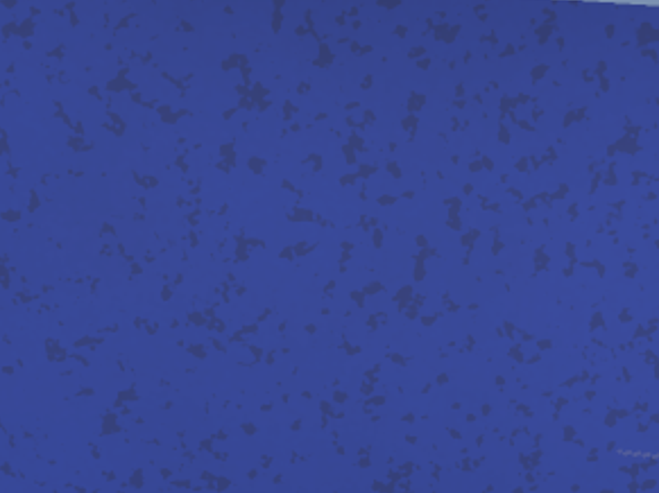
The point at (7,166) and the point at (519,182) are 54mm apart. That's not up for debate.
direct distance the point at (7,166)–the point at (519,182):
54mm.
